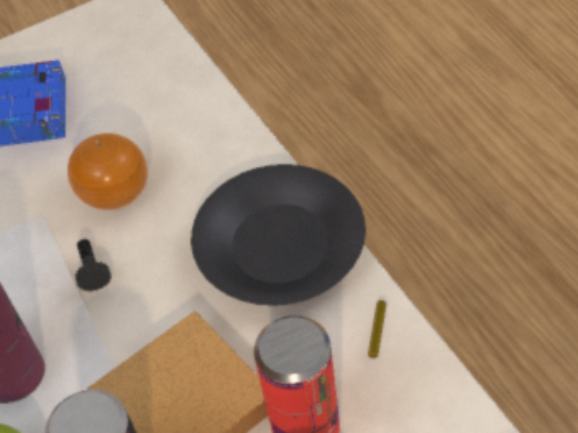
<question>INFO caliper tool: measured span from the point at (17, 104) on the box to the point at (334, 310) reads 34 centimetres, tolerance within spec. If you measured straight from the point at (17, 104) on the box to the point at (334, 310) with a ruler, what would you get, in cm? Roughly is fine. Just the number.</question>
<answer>34</answer>
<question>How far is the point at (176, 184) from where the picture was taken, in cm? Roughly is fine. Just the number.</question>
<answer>91</answer>
